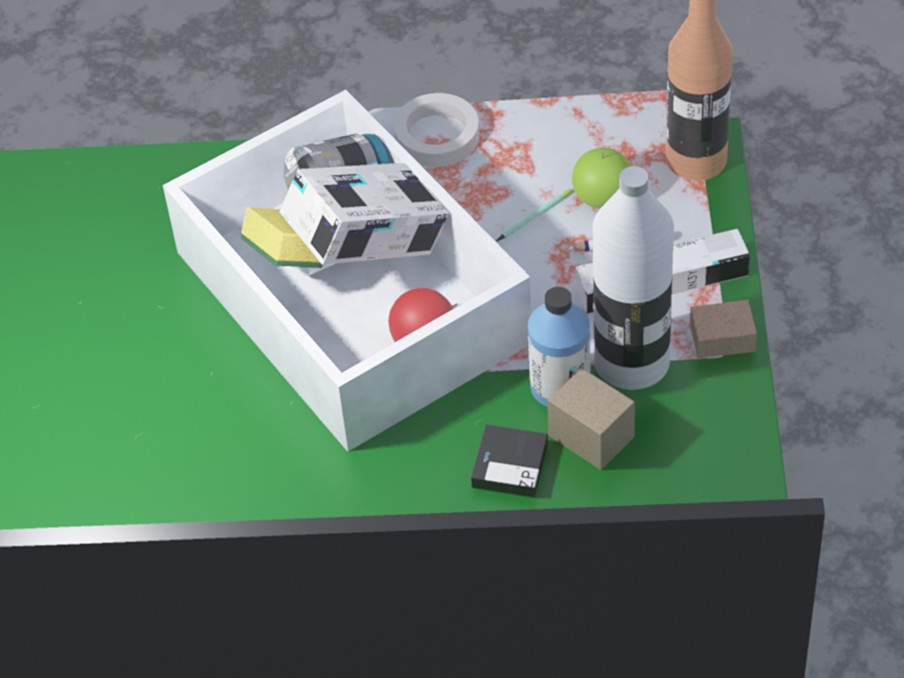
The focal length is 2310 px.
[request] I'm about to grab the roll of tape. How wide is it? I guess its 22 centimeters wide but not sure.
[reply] Looks like 10 centimeters.
